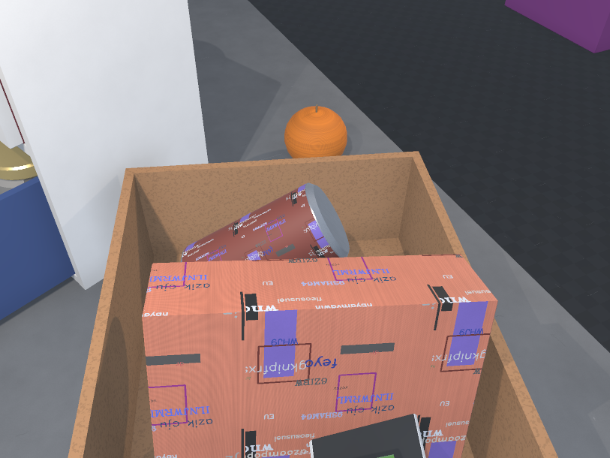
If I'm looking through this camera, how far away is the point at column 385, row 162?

58.1 cm

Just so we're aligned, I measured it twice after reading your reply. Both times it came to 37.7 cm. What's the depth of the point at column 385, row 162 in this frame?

37.7 cm

